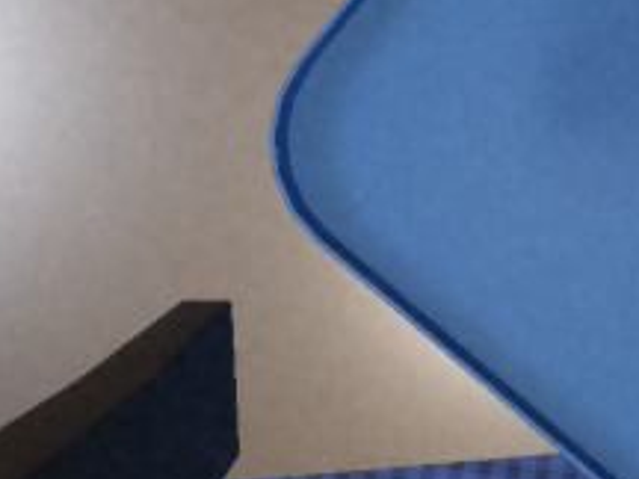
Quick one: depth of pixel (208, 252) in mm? 401 millimetres
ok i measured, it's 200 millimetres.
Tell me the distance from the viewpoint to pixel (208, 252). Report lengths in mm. 200 millimetres
